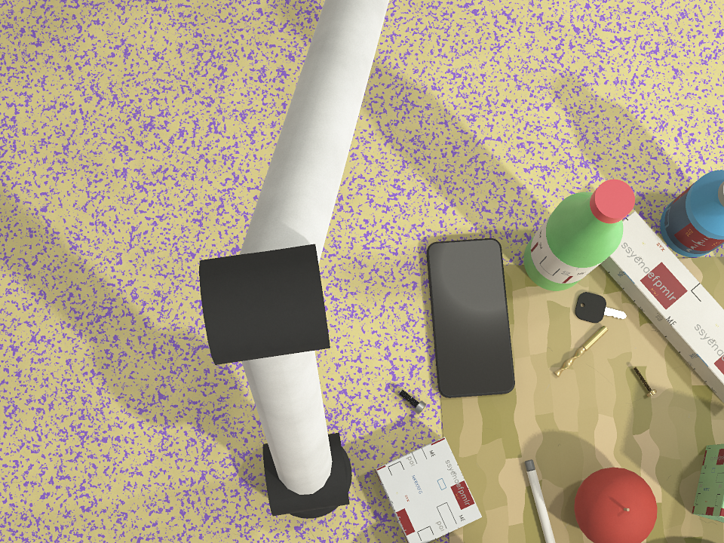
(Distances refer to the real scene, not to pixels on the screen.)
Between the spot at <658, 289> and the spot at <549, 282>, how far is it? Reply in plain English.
A string stretched from the spot at <549, 282> to the spot at <658, 289> would measure 9.9 cm.
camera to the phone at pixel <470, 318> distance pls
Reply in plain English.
Along the camera's viewing axis, the phone at pixel <470, 318> is 102.1 cm out.
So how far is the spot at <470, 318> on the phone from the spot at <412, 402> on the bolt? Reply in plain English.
The vector from the spot at <470, 318> on the phone to the spot at <412, 402> on the bolt has a length of 9.5 cm.
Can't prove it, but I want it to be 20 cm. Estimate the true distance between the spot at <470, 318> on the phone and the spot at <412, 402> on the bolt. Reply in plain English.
The 3D distance between the spot at <470, 318> on the phone and the spot at <412, 402> on the bolt comes to 9.5 cm.
